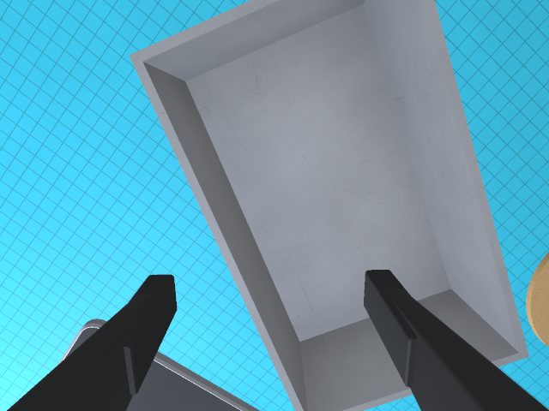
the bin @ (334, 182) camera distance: 19.7 cm
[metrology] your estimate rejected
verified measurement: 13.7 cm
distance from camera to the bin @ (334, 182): 13.7 cm
